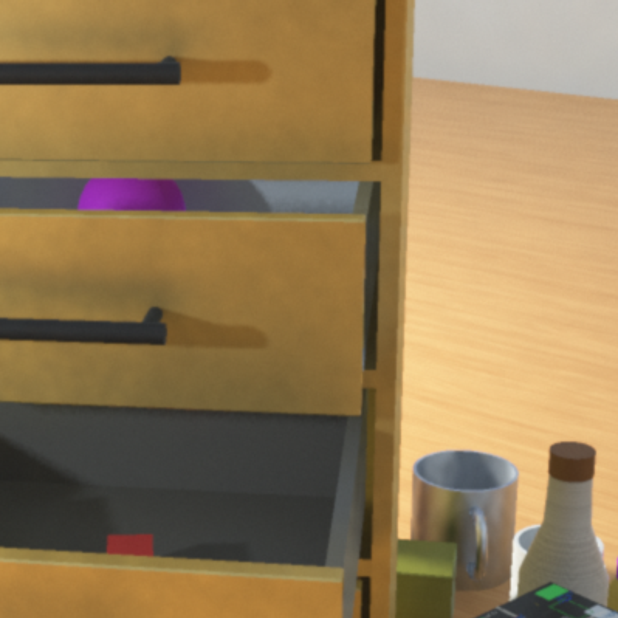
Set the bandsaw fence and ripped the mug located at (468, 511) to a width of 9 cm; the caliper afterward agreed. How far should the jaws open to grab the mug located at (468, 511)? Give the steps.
Actual span ≈ 9.0 cm (your figure)
So the width is 9.0 cm.
